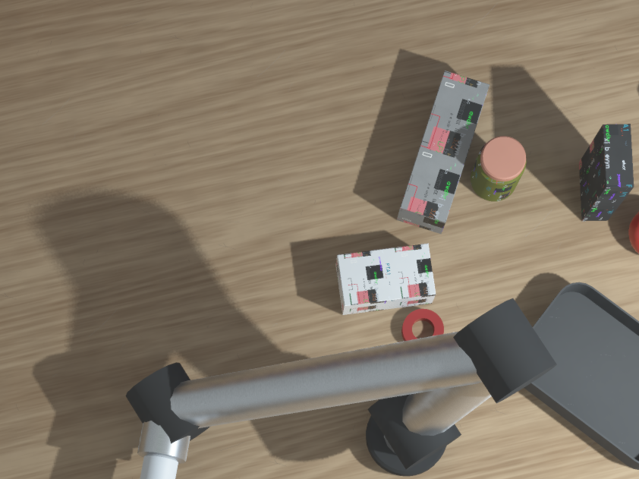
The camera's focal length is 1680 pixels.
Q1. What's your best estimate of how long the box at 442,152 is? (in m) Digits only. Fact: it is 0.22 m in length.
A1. 0.22

